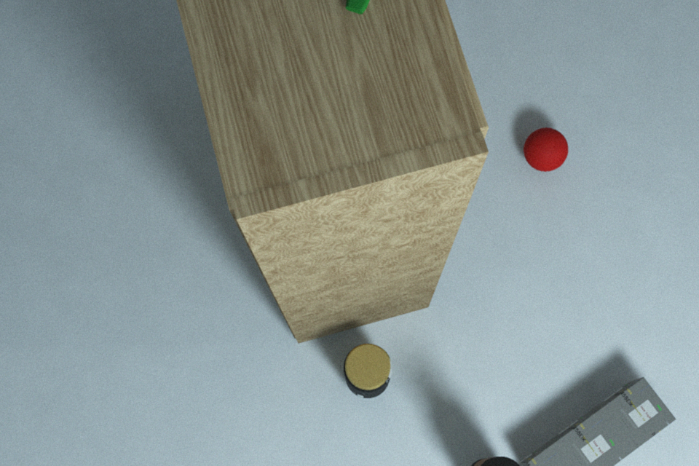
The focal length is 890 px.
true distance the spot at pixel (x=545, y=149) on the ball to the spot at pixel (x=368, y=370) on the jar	16.9in.
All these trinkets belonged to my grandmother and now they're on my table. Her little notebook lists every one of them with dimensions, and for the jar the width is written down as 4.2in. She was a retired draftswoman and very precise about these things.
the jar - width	4.2in.
